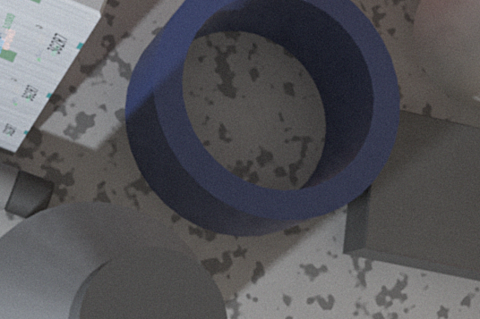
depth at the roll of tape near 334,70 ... 45 centimetres
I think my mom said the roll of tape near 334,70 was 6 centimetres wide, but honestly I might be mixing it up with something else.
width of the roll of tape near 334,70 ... 10 centimetres
